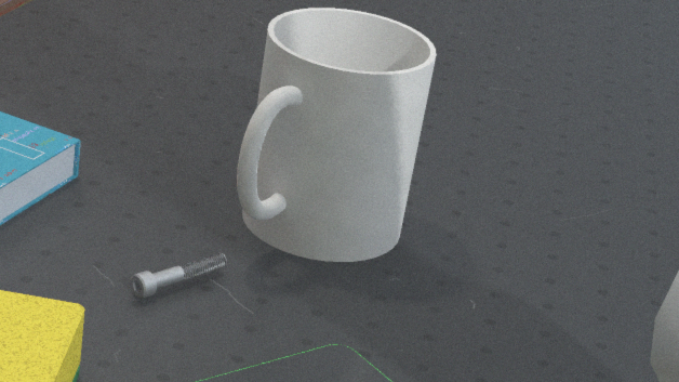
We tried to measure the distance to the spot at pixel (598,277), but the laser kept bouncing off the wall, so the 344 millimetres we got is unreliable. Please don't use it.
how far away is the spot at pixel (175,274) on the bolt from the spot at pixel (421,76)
161 millimetres

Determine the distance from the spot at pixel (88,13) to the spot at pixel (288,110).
338 millimetres

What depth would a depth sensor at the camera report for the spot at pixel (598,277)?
853 millimetres

